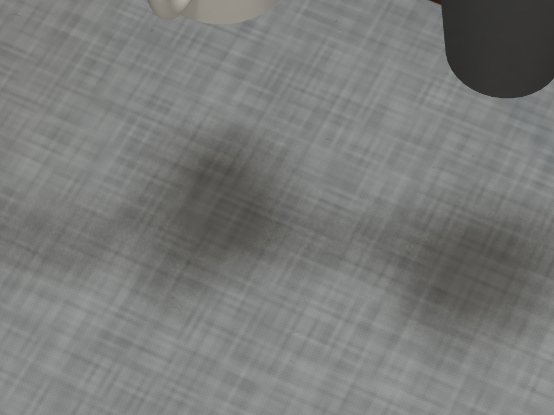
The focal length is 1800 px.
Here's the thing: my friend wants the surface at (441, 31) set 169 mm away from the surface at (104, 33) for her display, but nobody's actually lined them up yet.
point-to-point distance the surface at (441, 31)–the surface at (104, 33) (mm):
230
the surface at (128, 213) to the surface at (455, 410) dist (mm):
246
